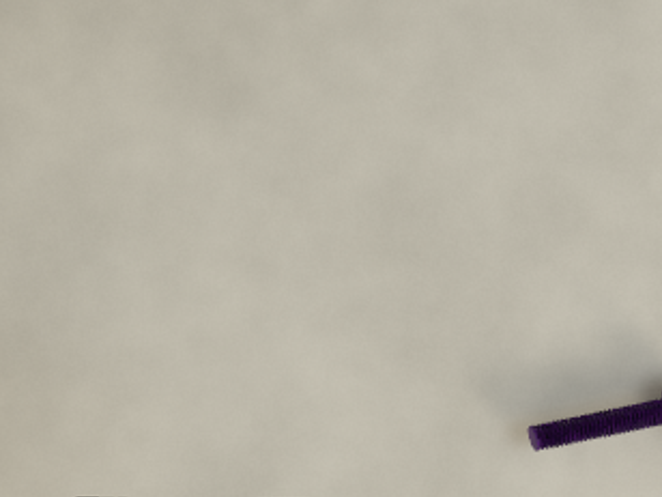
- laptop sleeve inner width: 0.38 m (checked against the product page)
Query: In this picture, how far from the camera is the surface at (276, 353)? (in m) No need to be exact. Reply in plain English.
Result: The range from the camera to the surface at (276, 353) is 0.28 m.
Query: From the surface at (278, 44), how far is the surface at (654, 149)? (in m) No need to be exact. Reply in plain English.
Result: The segment joining the surface at (278, 44) and the surface at (654, 149) has a length of 0.12 m.
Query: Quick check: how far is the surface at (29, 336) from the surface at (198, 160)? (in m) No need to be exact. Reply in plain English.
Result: The segment joining the surface at (29, 336) and the surface at (198, 160) has a length of 0.08 m.
